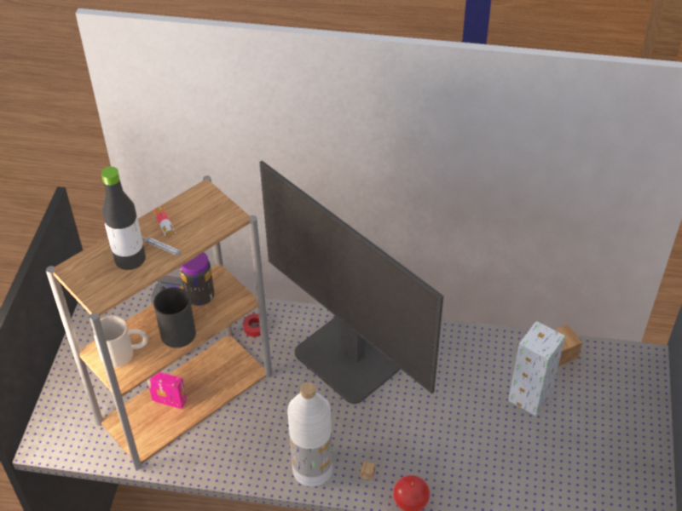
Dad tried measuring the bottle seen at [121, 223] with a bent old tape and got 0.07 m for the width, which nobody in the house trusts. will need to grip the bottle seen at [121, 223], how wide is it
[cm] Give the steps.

Distance ≈ 198.2 cm
Edges: (105, 221), (136, 214)
Size in pixels = √((136 - 105)² + (221 - 214)²) = 32 px
Focal length ≈ 1090 px
Actual size = distance · size in pixels / focal length = 198.2 · 32 / 1090 = 5.8 cm
